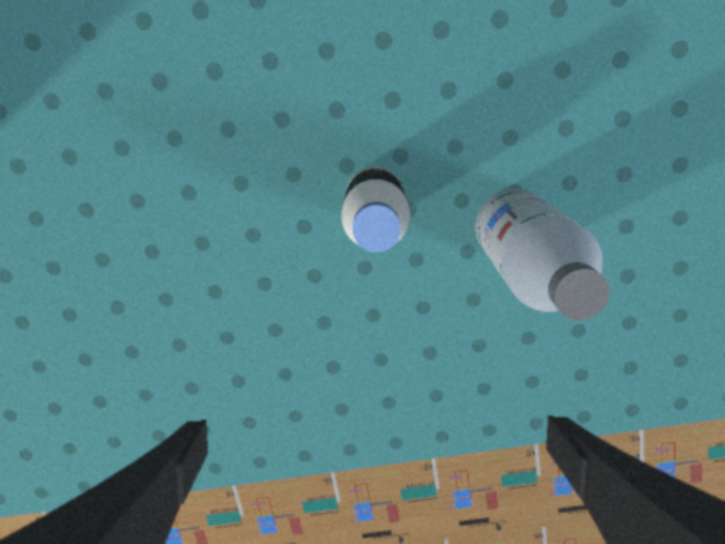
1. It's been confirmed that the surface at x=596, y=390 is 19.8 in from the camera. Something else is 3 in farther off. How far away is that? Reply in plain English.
That would be 22.8 in.
